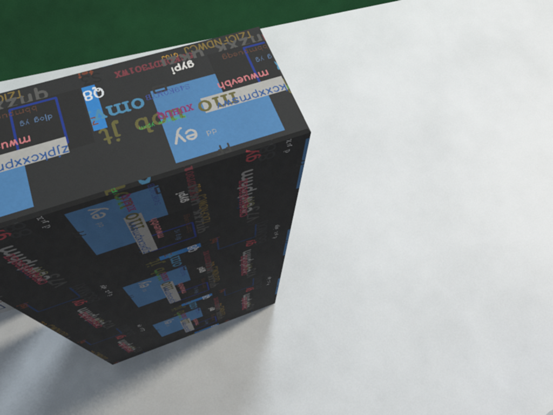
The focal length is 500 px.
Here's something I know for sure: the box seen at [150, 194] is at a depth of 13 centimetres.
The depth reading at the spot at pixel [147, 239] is 15 centimetres.
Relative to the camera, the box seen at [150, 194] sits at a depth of 13 centimetres.
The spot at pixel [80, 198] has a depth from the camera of 12 centimetres.
